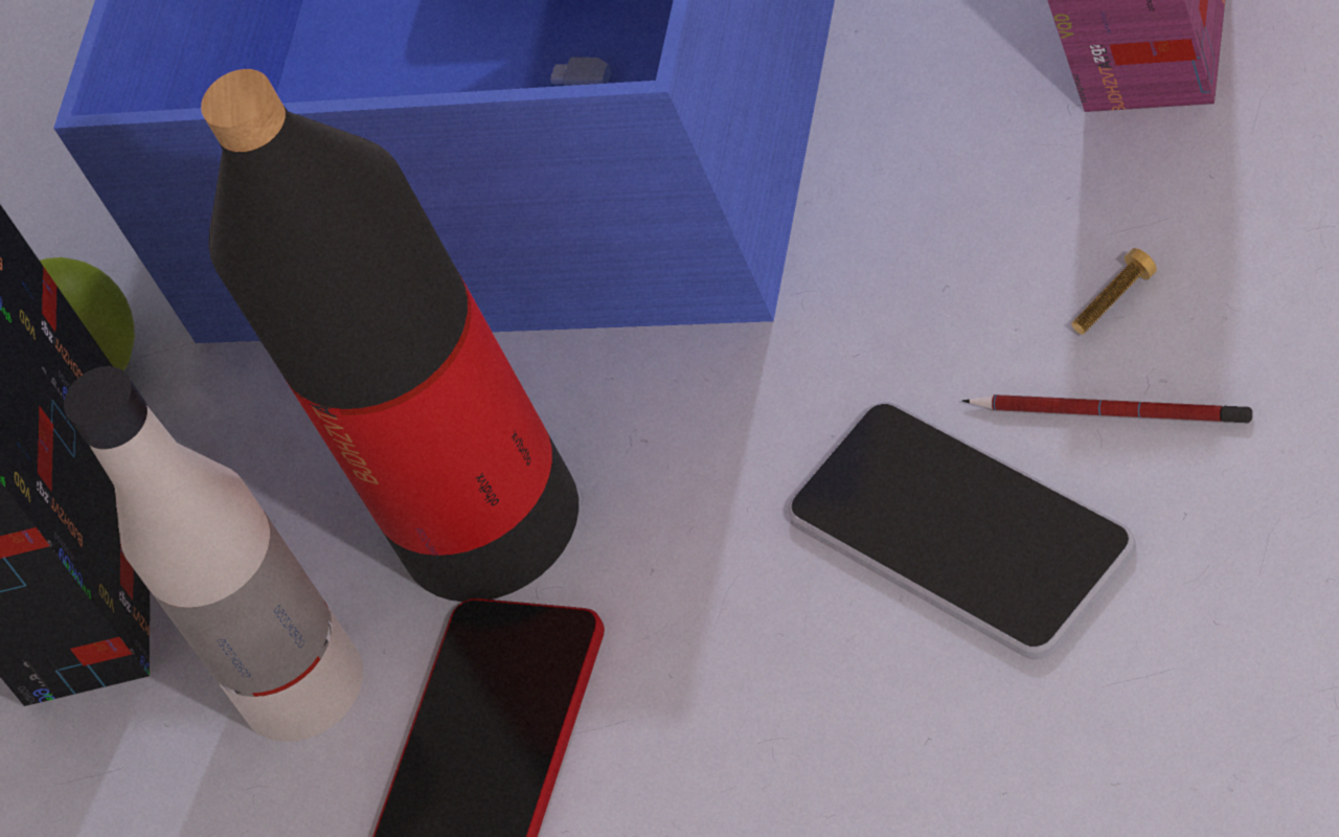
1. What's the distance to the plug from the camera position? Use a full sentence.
The plug has a depth from the camera of 1.93 m.
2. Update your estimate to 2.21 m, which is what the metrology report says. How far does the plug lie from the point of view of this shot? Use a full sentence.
The distance between the lens and the plug is 2.21 m.
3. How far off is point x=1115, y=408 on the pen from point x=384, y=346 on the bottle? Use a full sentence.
Taking depth into account, point x=384, y=346 on the bottle and point x=1115, y=408 on the pen are 0.38 m apart.
